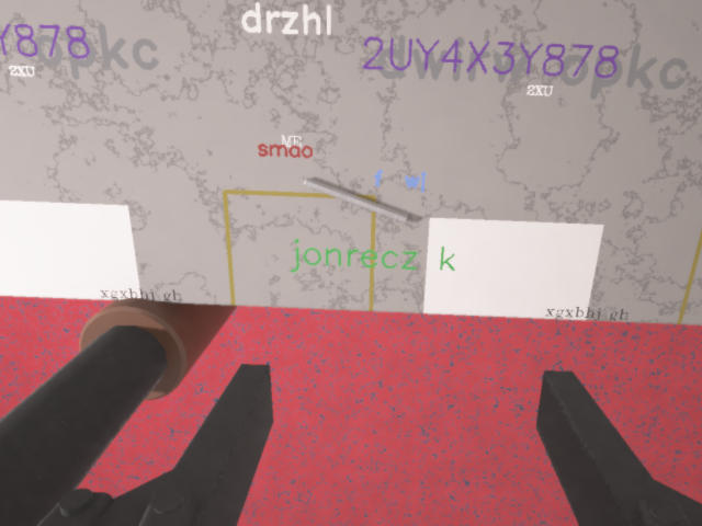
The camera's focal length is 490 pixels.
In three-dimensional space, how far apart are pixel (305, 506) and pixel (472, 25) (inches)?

It comes to 64.7 in.

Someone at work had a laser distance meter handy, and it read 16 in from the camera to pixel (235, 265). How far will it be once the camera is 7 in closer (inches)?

Going by the figure you gave, it's 9 in.

